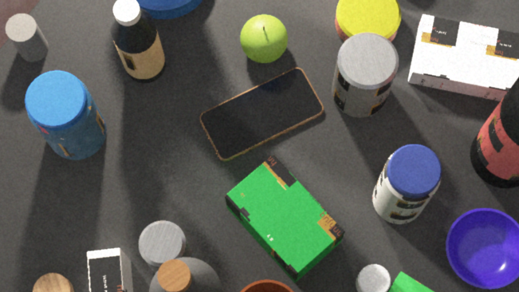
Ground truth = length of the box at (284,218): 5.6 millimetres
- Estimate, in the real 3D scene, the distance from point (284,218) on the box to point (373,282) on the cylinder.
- 135 millimetres
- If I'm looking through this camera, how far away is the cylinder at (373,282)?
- 1076 millimetres
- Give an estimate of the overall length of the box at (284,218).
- That 5.6 millimetres doesn't fit this picture. I'd estimate 134 millimetres.
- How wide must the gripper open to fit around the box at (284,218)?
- 84 millimetres
